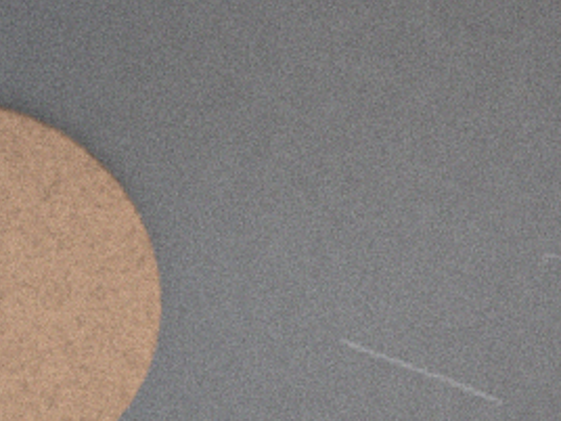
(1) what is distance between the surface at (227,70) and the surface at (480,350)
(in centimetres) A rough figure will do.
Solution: 9 centimetres
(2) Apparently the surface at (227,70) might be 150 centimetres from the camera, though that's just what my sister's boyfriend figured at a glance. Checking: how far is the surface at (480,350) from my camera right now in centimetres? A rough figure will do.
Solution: 24 centimetres
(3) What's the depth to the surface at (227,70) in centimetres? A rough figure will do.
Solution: 21 centimetres
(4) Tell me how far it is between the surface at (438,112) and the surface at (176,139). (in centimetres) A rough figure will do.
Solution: 5 centimetres
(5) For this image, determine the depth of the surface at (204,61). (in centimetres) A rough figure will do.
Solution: 21 centimetres
